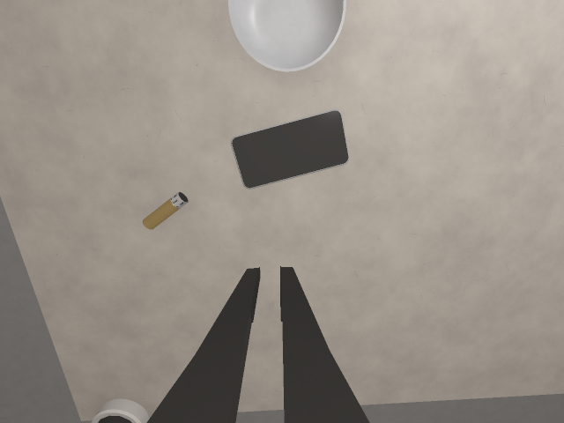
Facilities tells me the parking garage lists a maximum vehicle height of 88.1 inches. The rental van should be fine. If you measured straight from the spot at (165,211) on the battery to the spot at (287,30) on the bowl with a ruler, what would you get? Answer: ~10.6 inches
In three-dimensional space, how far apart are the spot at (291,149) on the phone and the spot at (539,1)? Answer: ~13.4 inches
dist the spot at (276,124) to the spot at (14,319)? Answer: ~64.5 inches
